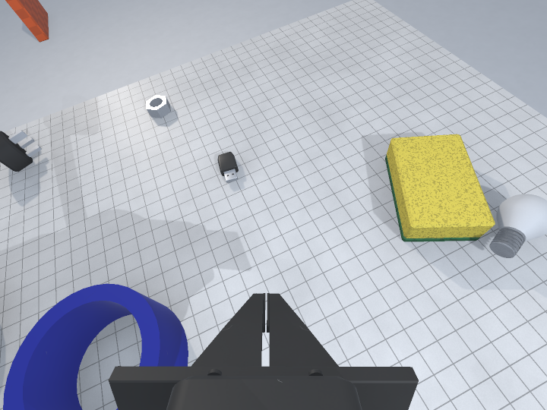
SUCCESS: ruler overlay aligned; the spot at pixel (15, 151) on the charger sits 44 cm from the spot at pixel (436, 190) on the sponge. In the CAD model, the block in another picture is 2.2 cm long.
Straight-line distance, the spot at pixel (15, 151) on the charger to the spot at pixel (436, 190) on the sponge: 44 cm.
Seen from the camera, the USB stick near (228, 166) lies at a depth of 30.7 cm.
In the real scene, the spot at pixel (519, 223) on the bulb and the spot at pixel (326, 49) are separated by 31.5 cm, point to point.
